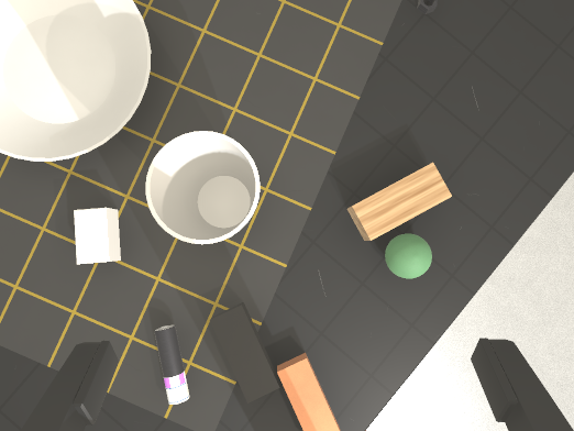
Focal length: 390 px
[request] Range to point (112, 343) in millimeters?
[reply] Around 359 mm
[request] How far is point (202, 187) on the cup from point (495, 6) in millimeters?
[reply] Around 333 mm
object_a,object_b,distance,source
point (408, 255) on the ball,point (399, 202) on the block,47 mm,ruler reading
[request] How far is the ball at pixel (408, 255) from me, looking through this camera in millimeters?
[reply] Around 327 mm
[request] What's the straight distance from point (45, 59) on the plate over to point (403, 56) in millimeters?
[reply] Around 336 mm
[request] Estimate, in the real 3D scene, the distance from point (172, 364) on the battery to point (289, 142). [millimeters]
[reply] Around 225 mm
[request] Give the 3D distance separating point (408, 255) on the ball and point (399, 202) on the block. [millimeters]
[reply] 47 mm
